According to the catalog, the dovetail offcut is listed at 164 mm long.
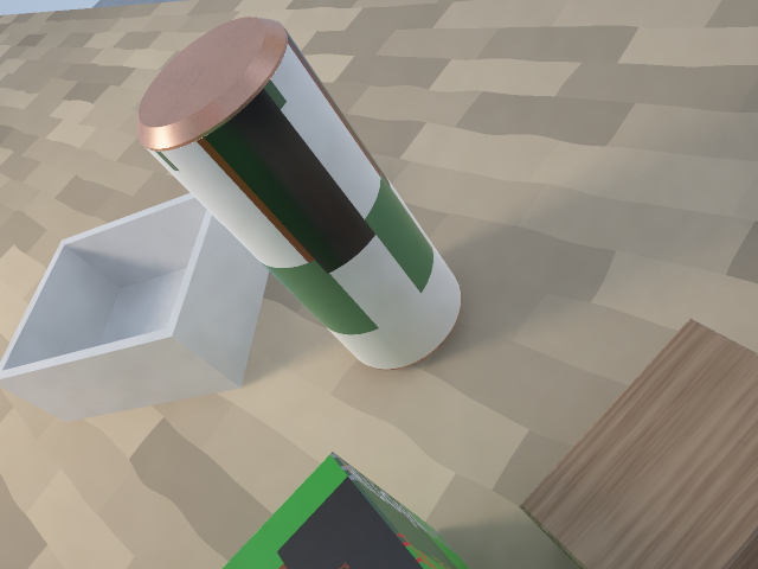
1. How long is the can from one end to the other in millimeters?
137
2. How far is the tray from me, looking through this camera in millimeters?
387
